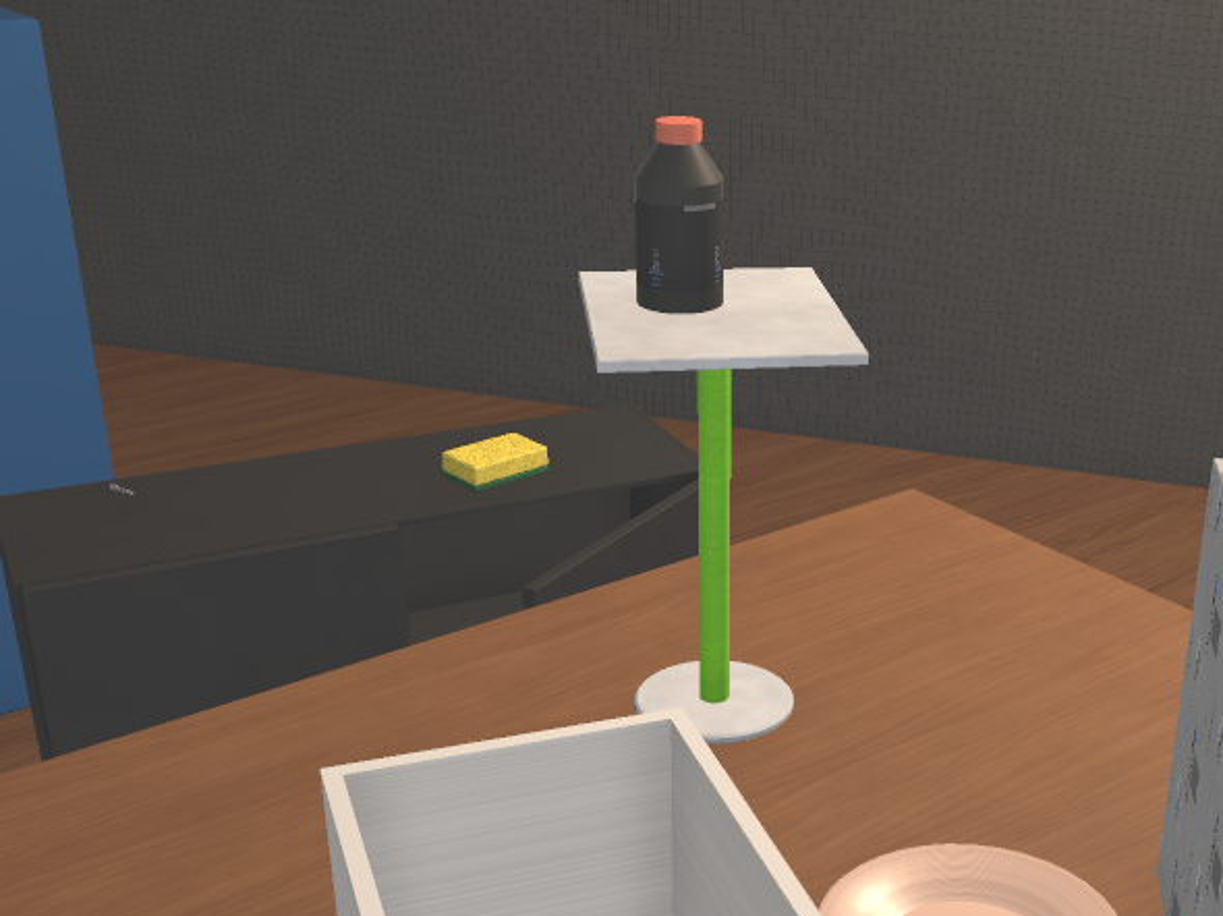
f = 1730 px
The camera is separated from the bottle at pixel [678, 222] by 45.5 inches.
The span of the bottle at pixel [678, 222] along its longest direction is 5.1 inches.
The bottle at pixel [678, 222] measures 2.3 inches across.
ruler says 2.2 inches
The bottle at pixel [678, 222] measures 2.2 inches across.
